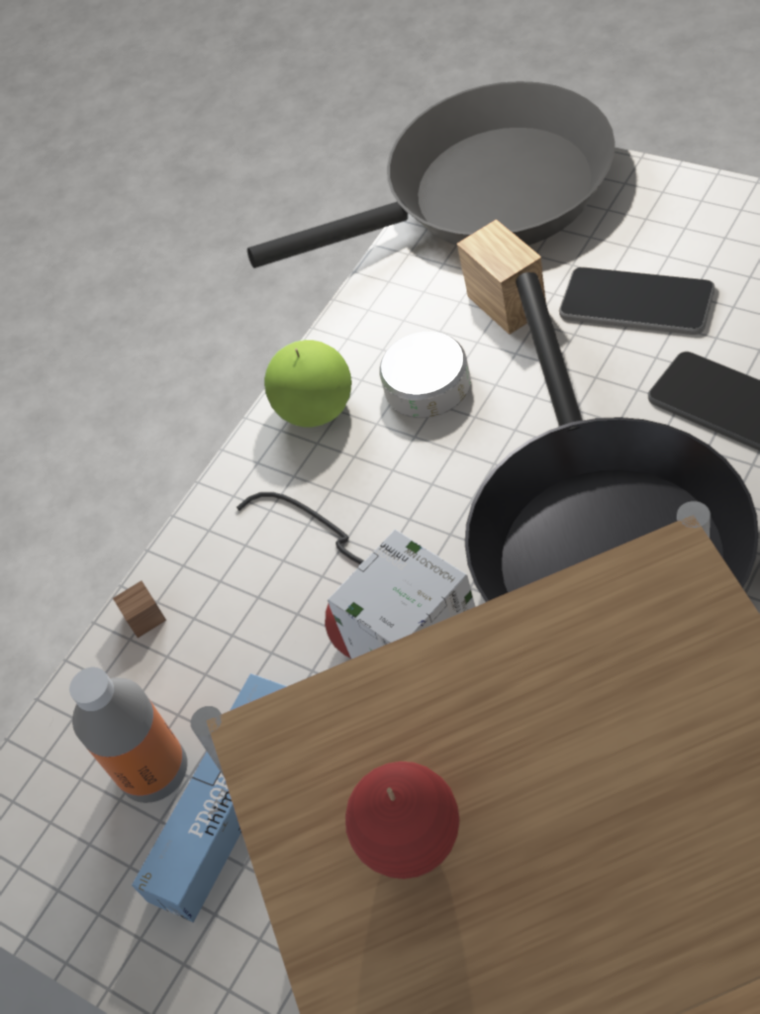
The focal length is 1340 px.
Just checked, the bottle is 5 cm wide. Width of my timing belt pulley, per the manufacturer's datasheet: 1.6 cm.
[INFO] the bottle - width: 5 cm.
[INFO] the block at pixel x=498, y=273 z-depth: 108 cm.
